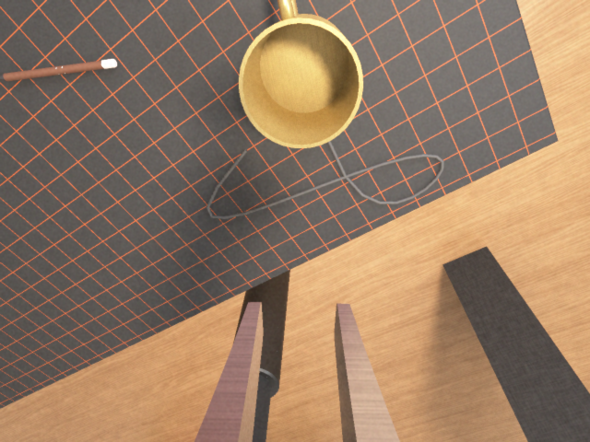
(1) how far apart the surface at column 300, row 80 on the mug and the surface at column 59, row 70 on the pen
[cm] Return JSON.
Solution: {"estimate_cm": 23.9}
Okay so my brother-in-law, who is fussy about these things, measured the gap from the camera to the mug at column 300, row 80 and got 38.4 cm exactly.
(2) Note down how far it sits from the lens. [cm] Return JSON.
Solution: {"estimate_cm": 38.4}
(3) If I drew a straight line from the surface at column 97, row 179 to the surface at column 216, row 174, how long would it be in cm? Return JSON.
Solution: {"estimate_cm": 15.4}
